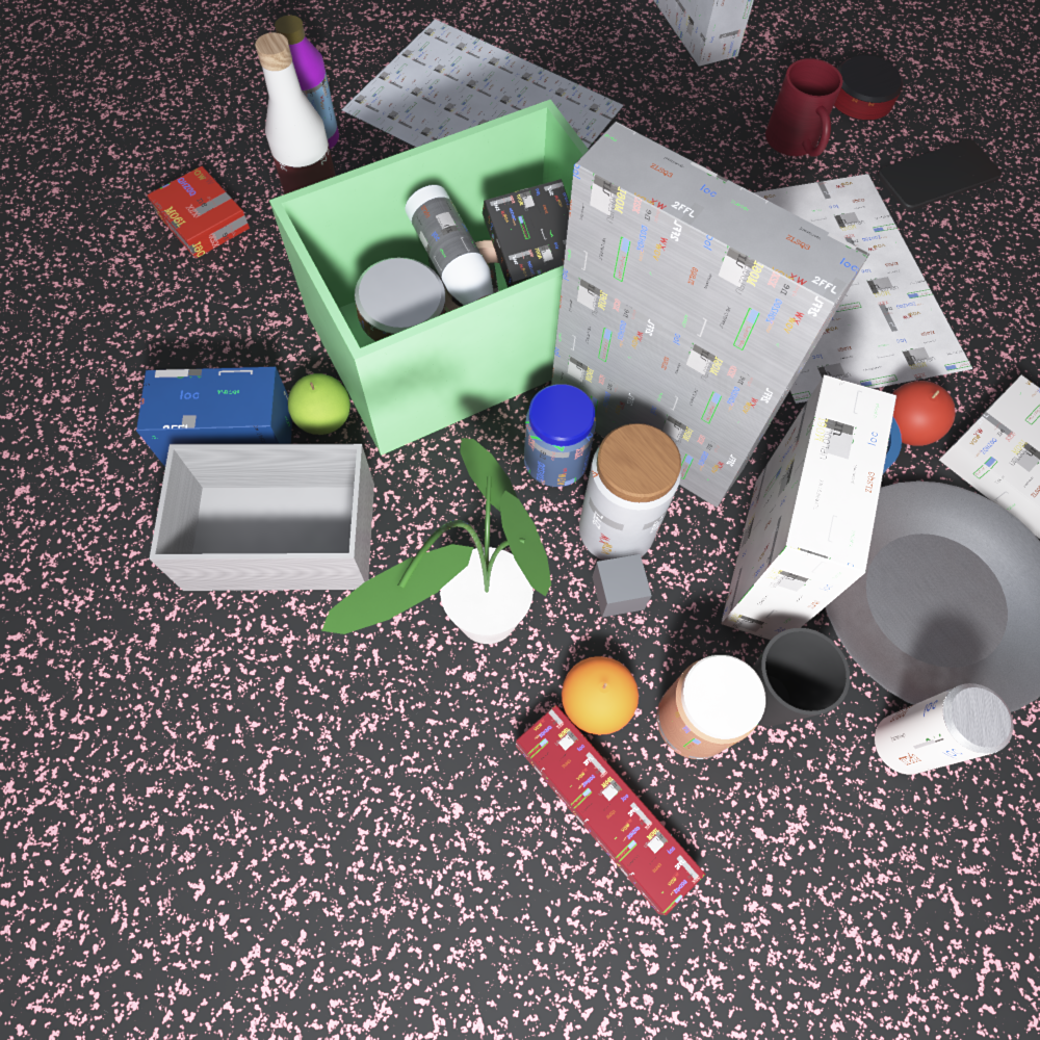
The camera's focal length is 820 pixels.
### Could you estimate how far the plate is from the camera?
~80.1 cm

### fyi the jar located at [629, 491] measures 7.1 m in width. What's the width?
It looks closer to 7.1 cm, so I'd double-check that 7.1 m.

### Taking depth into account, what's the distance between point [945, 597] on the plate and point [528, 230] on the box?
~53.6 cm

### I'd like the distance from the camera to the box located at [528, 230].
~77.9 cm

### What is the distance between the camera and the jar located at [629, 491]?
~67.5 cm

